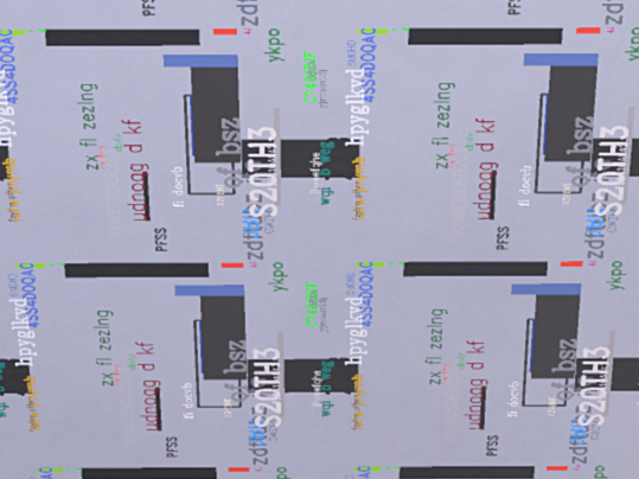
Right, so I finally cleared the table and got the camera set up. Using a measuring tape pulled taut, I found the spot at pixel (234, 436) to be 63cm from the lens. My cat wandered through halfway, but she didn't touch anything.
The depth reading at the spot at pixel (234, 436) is 63cm.
